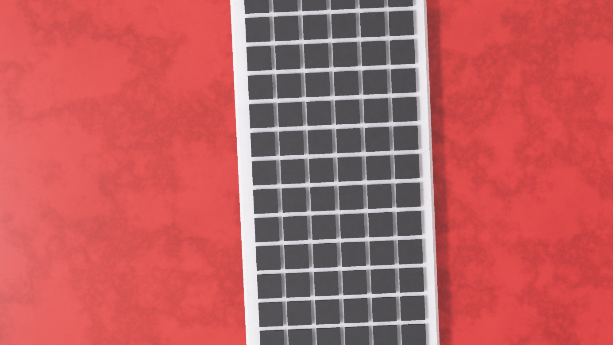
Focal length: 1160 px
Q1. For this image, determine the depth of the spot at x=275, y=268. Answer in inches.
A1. The distance from the camera to the spot at x=275, y=268 is 30.5 inches.

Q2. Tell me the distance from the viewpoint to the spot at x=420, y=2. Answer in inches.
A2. Seen from the camera, the spot at x=420, y=2 lies at a depth of 30.3 inches.

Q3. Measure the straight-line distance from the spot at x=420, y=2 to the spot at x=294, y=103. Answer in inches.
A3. The direct distance between the spot at x=420, y=2 and the spot at x=294, y=103 works out to 4.2 inches.

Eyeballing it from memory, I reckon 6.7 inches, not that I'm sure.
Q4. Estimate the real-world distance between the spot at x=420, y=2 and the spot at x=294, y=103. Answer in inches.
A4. A straight line from the spot at x=420, y=2 to the spot at x=294, y=103 would be 4.2 inches long.

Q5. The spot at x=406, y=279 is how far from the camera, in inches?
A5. Along the camera's viewing axis, the spot at x=406, y=279 is 30.5 inches out.

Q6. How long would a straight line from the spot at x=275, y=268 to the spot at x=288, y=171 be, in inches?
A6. The Euclidean distance from the spot at x=275, y=268 to the spot at x=288, y=171 measures 2.6 inches.

